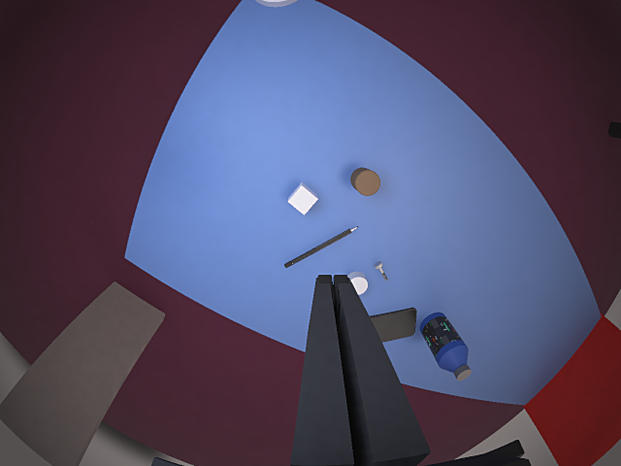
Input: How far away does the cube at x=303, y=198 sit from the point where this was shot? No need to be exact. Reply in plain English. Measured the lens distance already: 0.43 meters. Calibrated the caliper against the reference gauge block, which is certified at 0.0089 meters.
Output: The depth is 0.43 meters.
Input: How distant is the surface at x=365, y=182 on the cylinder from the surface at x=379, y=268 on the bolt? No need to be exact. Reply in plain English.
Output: It comes to 0.19 meters.
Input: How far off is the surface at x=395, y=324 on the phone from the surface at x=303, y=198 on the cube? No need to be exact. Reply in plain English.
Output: I get 0.37 meters.
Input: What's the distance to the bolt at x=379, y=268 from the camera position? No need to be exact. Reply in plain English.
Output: The camera is 0.5 meters from the bolt at x=379, y=268.
